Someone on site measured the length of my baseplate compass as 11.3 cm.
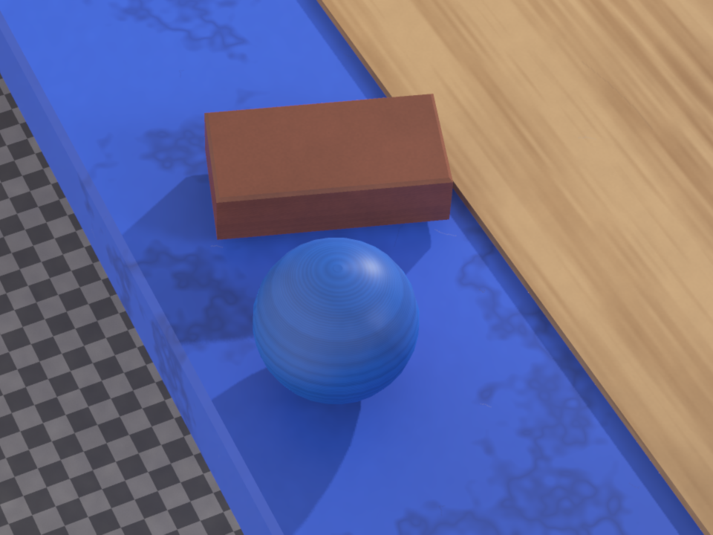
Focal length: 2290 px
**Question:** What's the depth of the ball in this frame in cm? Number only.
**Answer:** 52.7

